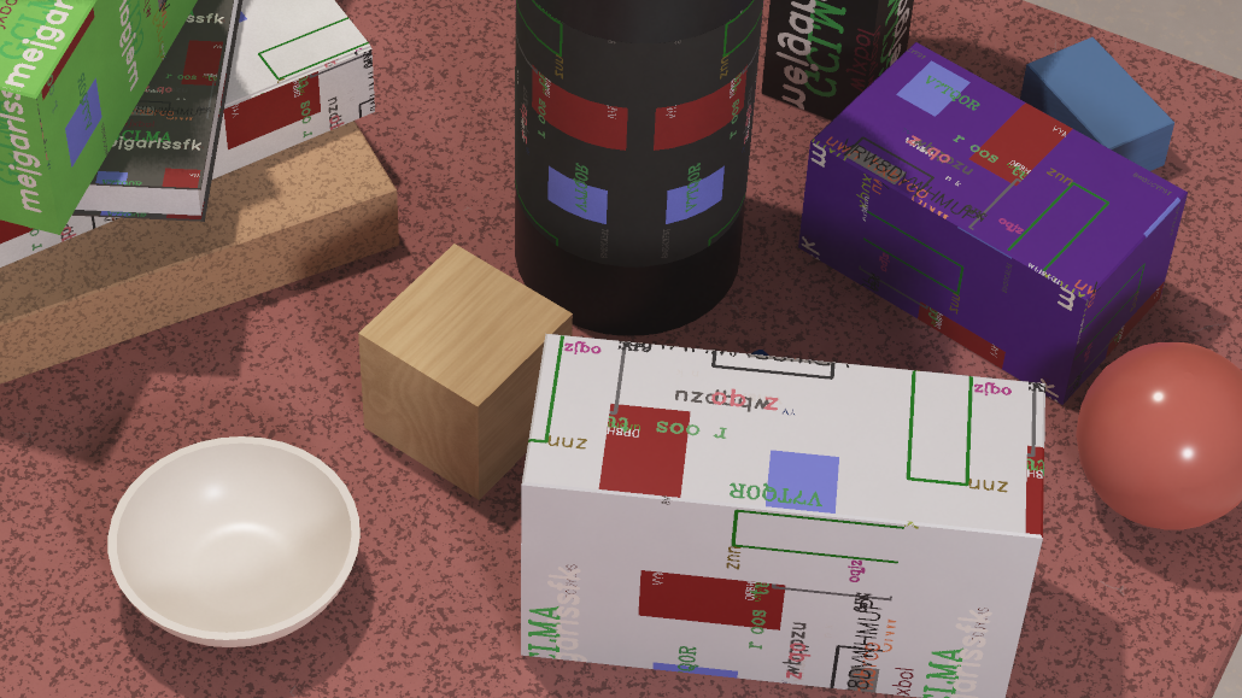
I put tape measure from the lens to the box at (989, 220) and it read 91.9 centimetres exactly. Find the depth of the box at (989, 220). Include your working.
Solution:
Distance from the camera ~ 91.9 cm (given)
So the depth is 91.9 cm.
